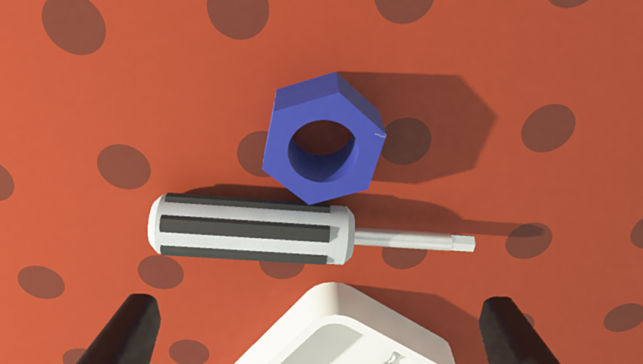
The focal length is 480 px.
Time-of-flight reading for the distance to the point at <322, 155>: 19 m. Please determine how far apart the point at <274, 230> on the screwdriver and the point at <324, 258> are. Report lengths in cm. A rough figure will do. 2 cm
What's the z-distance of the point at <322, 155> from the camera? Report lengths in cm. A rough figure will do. Roughly 19 cm. The 19 m figure must have the wrong number or unit.
